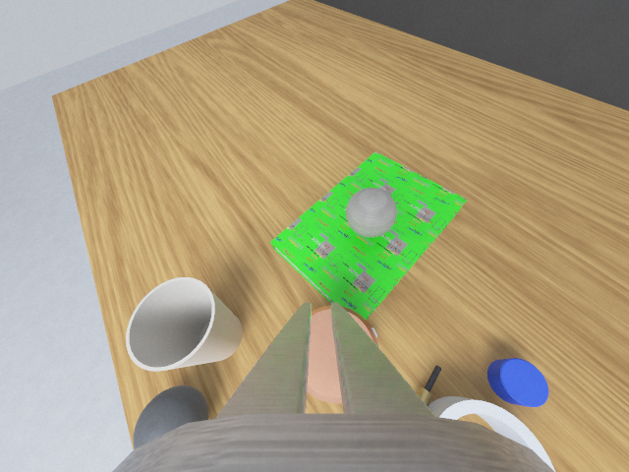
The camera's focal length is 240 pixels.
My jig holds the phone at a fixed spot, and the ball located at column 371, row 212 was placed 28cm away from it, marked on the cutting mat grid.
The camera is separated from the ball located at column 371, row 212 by 28cm.
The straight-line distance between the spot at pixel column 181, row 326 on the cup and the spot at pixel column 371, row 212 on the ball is 26cm.
